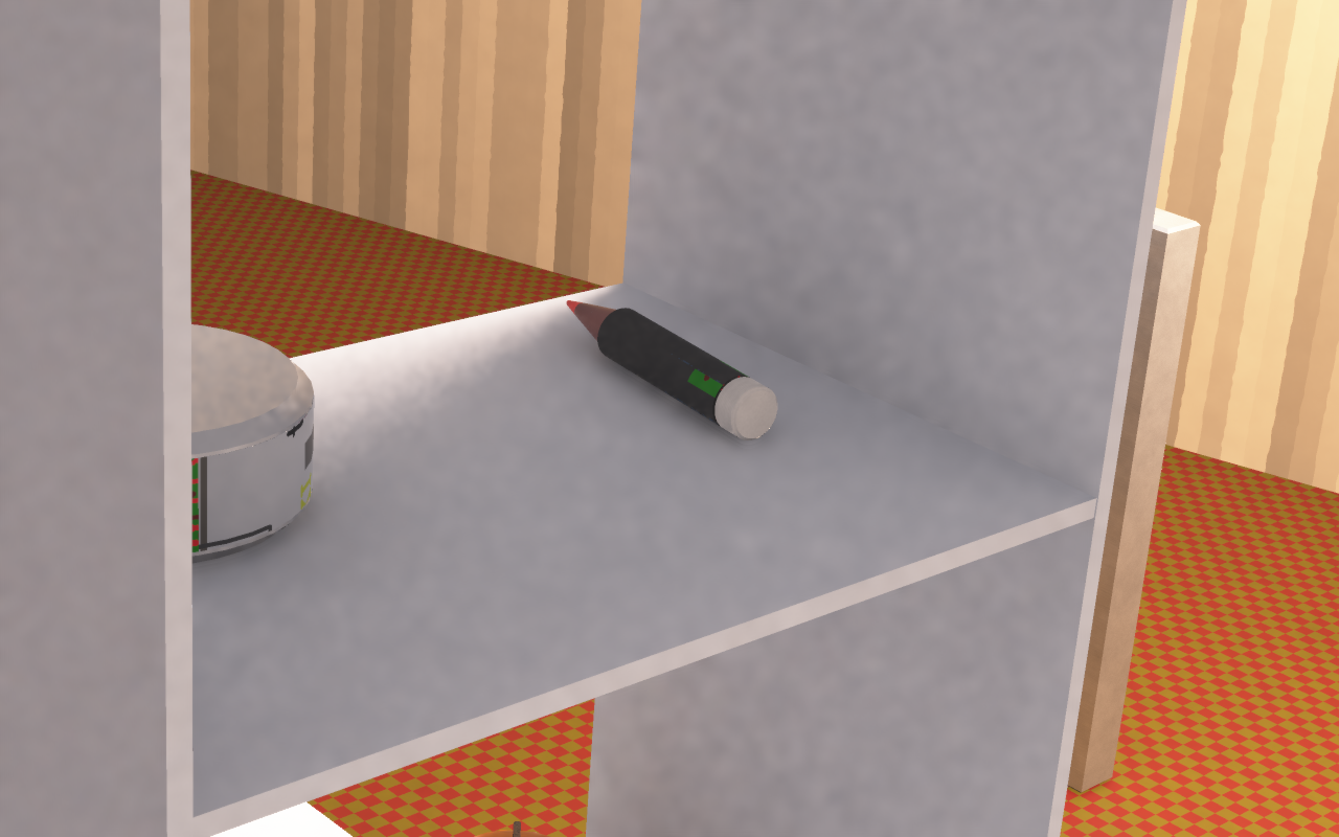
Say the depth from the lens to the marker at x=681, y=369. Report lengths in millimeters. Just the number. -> 721
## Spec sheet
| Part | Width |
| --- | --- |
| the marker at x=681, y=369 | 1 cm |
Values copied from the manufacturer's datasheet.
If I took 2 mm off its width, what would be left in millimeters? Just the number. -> 8
